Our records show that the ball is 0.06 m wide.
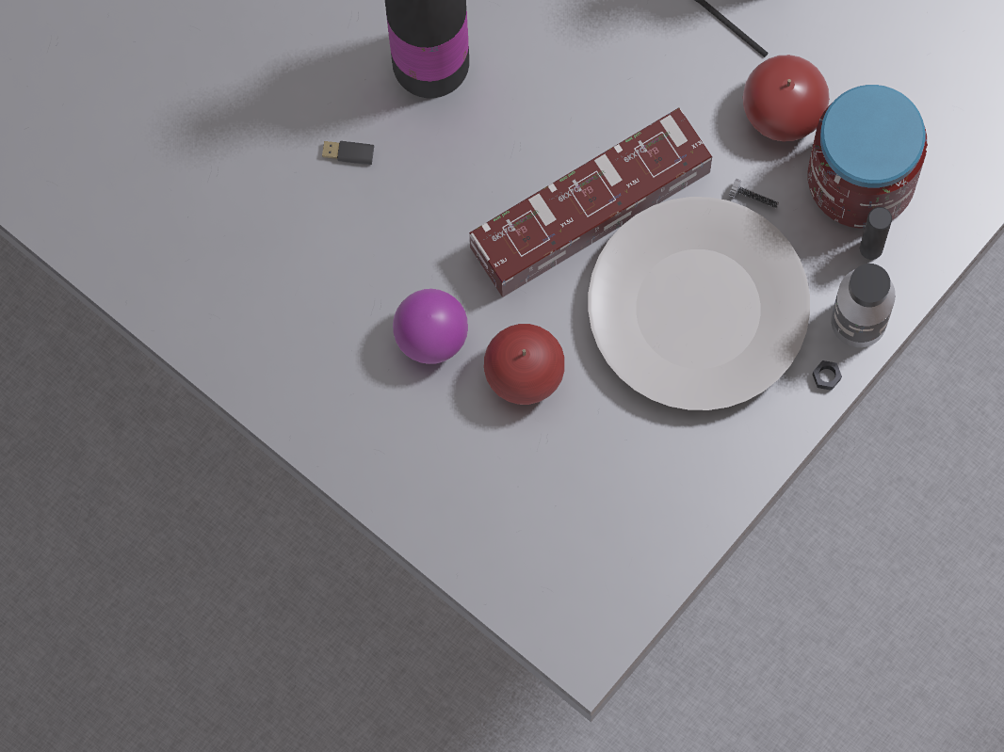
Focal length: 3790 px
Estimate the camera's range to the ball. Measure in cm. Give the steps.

True span = 6.0 cm (your figure)
Endpoints: (393, 326), (467, 326)
Apparent span = 467 - 393 = 74 px
Distance from the camera = focal length · true span / apparent span = 3790 · 6.0 / 74 = 307.3 cm
